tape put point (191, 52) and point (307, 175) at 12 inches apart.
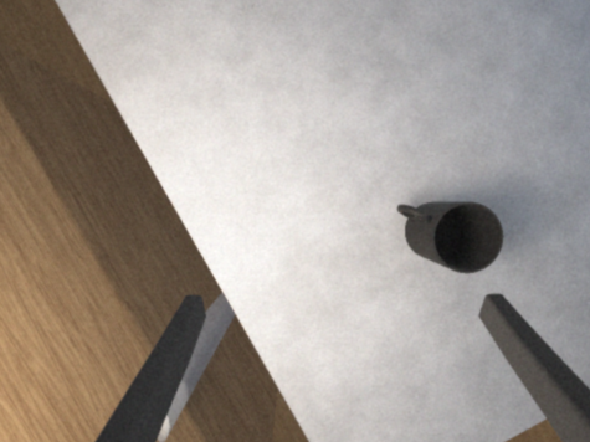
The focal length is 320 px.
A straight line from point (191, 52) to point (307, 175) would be 12 inches long.
